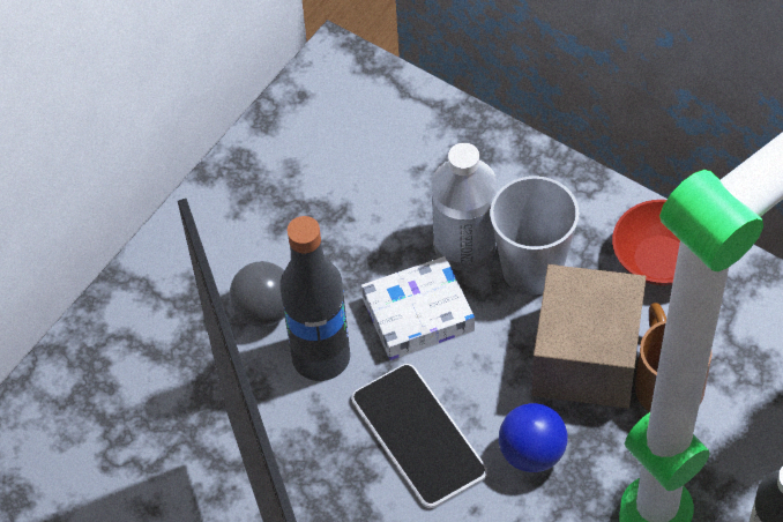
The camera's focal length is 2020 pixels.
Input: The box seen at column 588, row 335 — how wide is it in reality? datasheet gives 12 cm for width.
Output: 12 cm
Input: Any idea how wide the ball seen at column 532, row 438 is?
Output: 8 cm
